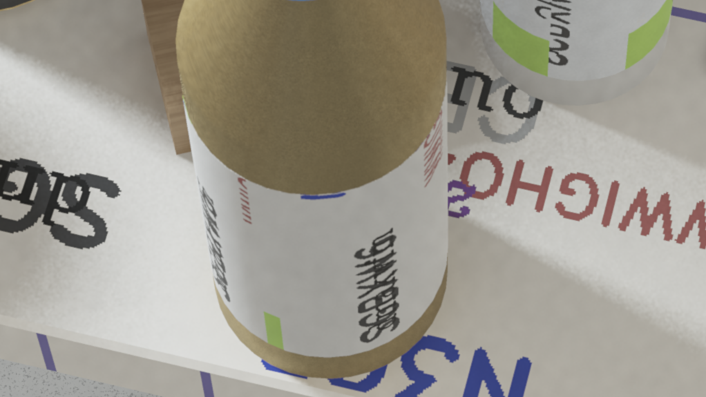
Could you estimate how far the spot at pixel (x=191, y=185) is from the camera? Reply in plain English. I'd say 891 millimetres.
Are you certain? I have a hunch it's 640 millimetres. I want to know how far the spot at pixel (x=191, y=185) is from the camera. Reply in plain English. Estimated at 891 millimetres.
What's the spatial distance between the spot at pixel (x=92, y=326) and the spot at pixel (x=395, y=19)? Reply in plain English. Estimated: 176 millimetres.
